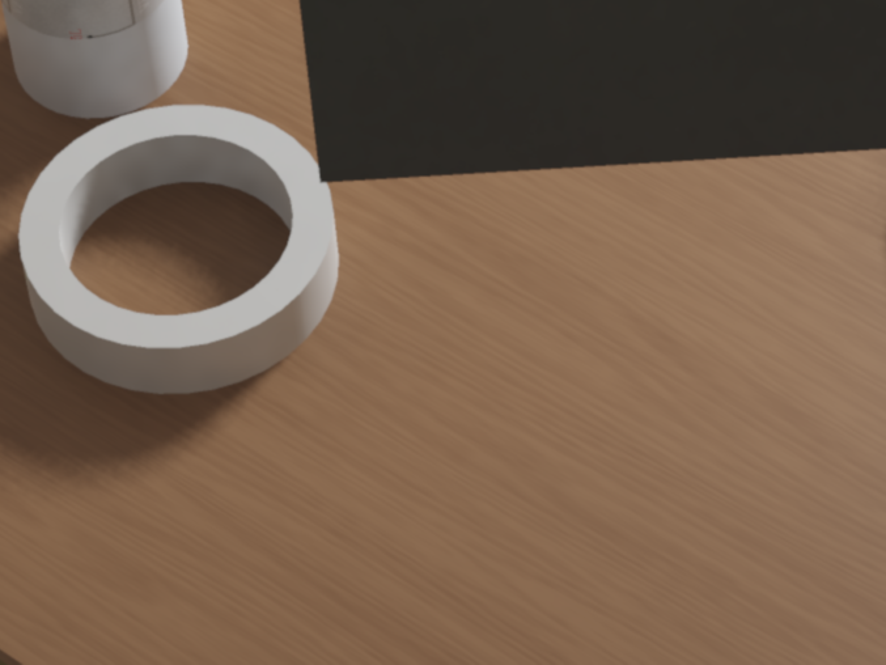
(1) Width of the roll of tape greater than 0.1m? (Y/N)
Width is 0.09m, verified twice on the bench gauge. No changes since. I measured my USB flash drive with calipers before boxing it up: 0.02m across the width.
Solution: N.
